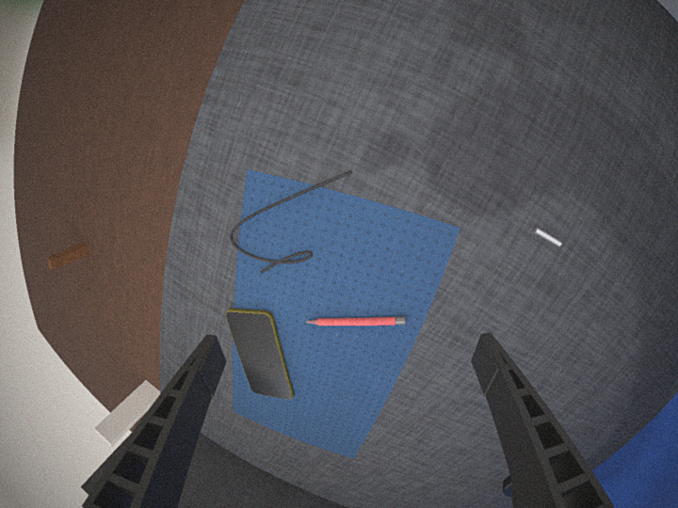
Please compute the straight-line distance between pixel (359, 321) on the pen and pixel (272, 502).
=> About 52.2 cm apart.
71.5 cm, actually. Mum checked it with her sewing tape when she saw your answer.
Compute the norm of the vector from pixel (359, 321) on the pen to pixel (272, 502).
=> 71.5 cm
